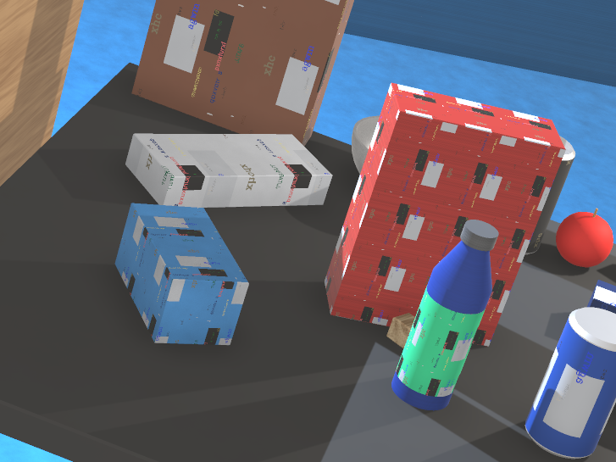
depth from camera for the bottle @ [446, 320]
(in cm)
approx. 155 centimeters
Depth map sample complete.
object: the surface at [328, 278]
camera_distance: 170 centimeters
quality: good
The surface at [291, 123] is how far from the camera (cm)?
approx. 193 centimeters
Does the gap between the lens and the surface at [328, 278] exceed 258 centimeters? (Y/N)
N
